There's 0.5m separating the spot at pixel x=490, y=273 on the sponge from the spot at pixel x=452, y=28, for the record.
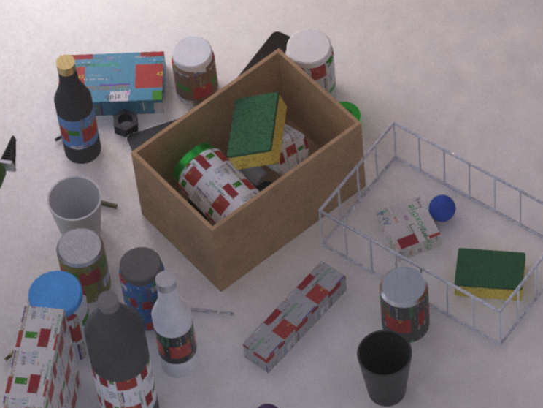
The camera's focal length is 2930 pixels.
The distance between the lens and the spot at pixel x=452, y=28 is 4.7m.
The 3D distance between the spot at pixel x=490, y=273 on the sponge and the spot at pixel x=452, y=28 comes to 0.5m.
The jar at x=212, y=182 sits 4.4m from the camera.
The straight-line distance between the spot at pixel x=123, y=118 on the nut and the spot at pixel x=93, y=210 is 0.2m.
